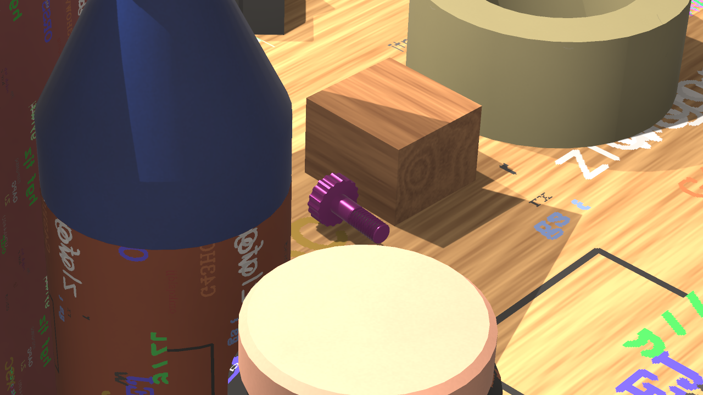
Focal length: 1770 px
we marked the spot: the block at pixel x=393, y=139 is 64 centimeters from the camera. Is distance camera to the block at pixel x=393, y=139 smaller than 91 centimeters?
Yes
